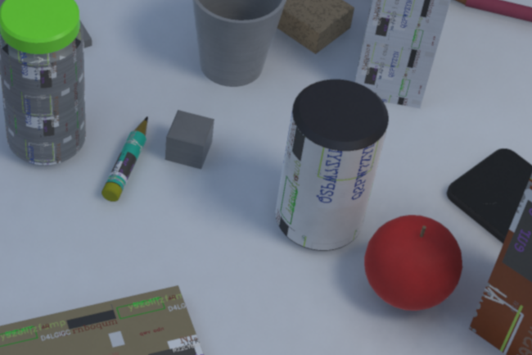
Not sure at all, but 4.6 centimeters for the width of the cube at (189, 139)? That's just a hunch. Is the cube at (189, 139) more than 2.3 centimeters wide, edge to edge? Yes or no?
yes

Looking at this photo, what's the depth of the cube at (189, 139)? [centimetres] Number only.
97.4

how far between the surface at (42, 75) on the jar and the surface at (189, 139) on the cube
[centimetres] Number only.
13.3

